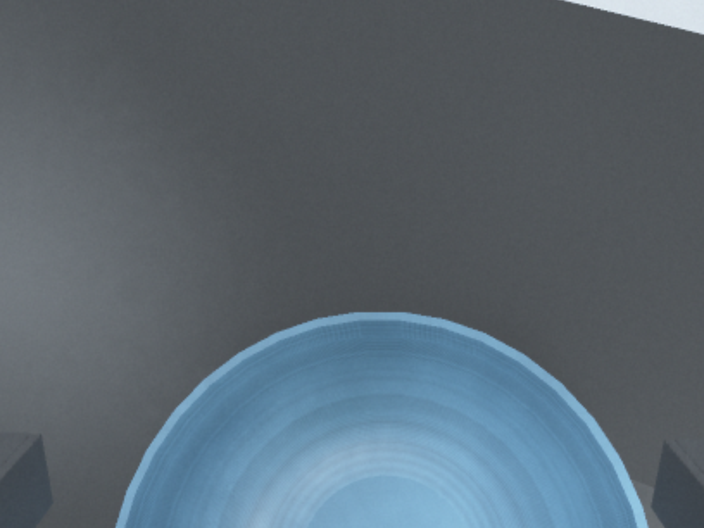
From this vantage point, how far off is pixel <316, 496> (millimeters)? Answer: 251
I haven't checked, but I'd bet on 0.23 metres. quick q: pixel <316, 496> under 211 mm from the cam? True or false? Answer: false
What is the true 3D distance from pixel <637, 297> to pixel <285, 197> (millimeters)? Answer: 162
